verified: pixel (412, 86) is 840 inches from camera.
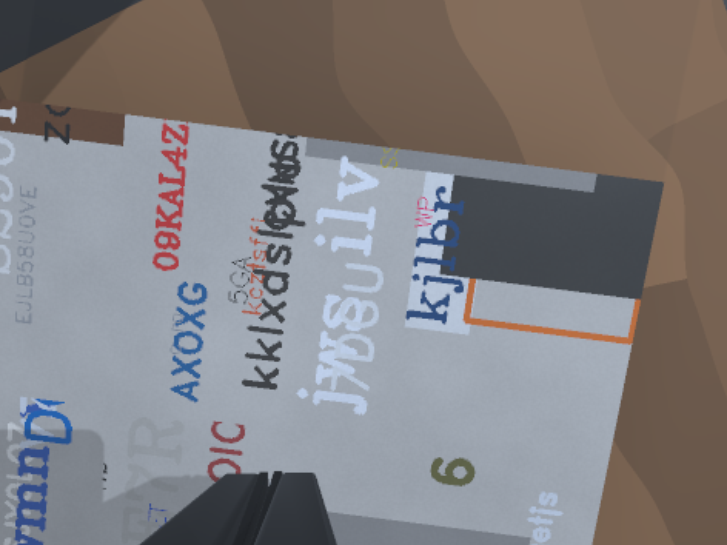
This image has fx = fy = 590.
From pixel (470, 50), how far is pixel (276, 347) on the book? about 4 inches
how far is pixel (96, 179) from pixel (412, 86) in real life about 3.6 inches
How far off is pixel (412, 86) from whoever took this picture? I think there's been a mix-up: it looks like 7 inches, not 840 inches.
